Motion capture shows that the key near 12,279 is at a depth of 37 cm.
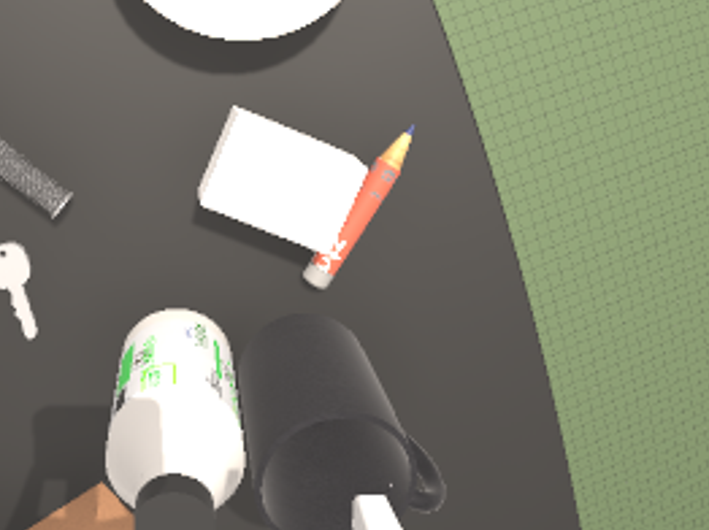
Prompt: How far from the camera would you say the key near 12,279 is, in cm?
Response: 37

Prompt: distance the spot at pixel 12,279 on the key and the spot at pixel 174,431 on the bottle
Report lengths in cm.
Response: 13.7

